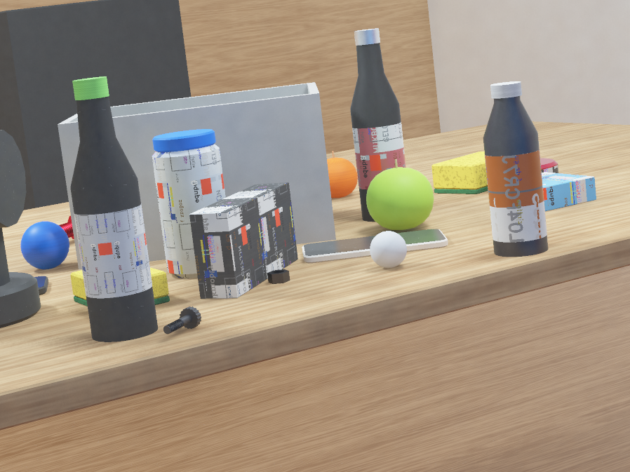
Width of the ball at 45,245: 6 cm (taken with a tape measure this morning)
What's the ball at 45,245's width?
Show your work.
Actual size ≈ 6.0 cm (as stated)
Answer: 6.0 cm
